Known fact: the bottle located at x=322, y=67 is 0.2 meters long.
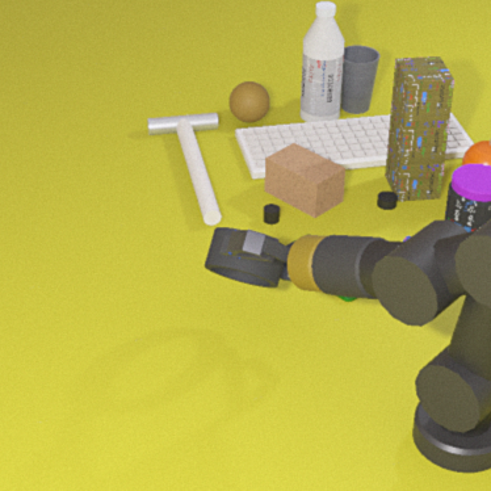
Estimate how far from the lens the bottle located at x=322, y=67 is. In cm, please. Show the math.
Actual size ≈ 20.0 cm (from the question)
Opposite edges: (320, 122), (325, 1)
Apparent size = sqrt((325 - 320)^2 + (122 - 1)^2) = 121 px
Focal length ≈ 1190 px
Depth = focal length * actual size / apparent size = 1190 * 20.0 / 121 = 196.7 cm
